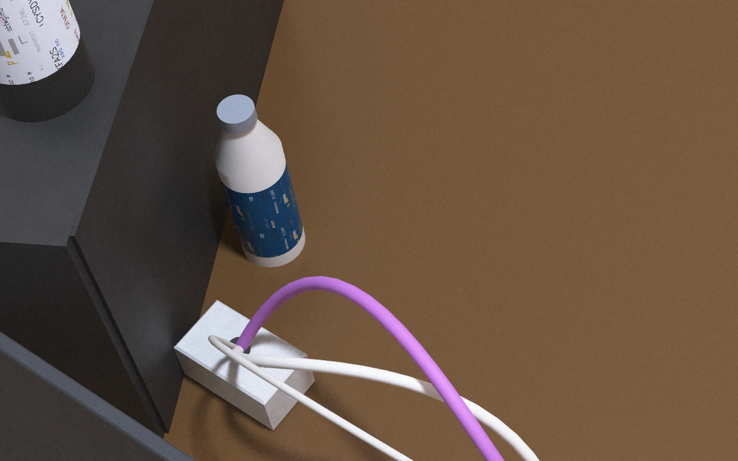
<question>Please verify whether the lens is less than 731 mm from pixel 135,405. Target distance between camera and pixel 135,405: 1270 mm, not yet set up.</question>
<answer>no</answer>
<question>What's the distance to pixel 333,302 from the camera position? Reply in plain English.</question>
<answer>About 1240 mm from the camera.</answer>
